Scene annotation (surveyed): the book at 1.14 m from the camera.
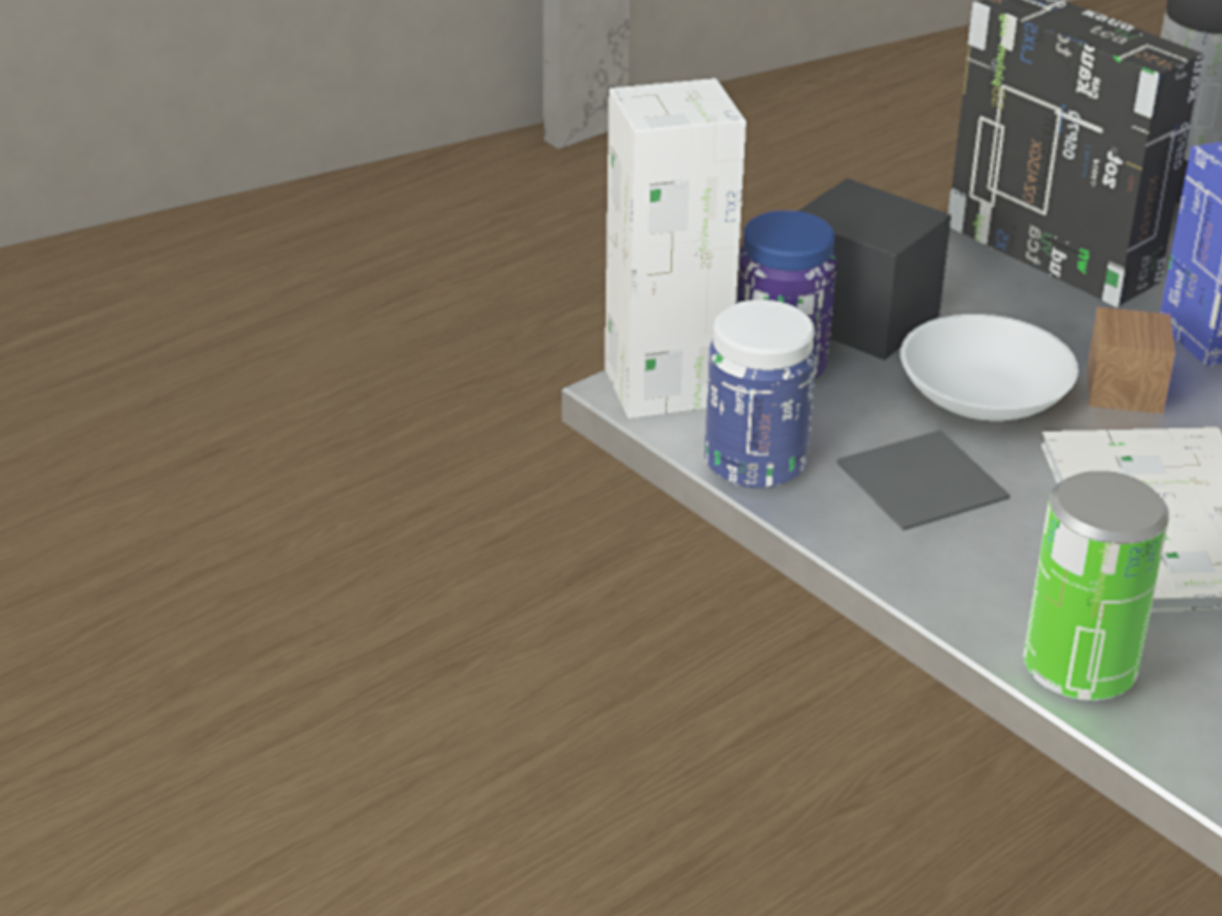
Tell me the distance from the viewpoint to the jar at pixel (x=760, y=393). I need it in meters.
1.12 m

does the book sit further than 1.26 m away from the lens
no

